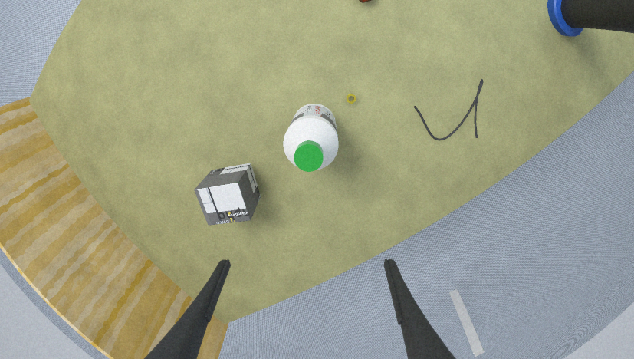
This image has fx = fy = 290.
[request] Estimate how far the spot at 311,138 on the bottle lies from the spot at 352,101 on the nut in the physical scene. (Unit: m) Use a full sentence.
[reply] Measured in 3D, the distance from the spot at 352,101 on the nut to the spot at 311,138 on the bottle is 0.13m.
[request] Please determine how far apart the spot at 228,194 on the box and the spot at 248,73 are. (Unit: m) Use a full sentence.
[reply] Taking depth into account, the spot at 228,194 on the box and the spot at 248,73 are 0.178m apart.
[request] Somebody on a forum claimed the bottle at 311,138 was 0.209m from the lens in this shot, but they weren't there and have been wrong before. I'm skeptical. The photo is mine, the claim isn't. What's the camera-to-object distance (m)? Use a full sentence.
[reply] The depth of the bottle at 311,138 is 0.3m.
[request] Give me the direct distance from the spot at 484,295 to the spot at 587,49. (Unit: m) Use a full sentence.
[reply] The straight-line distance between the spot at 484,295 and the spot at 587,49 is 1.771m.
